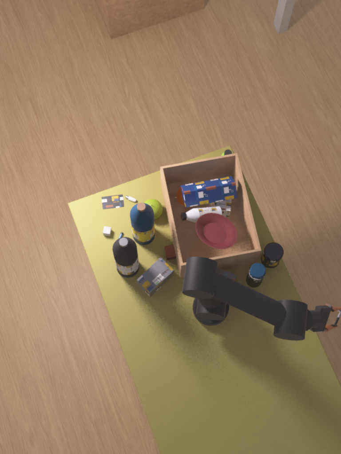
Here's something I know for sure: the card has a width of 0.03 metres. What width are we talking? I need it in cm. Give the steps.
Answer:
True span ≈ 3.0 cm (your figure)
No estimate is needed, so the answer is 3.0 cm.
